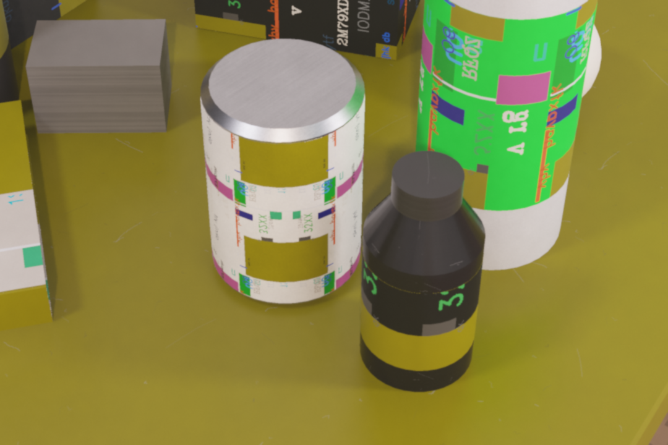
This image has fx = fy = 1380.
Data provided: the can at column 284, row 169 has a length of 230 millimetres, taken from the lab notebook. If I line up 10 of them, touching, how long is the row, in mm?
That comes to 2300 millimetres.
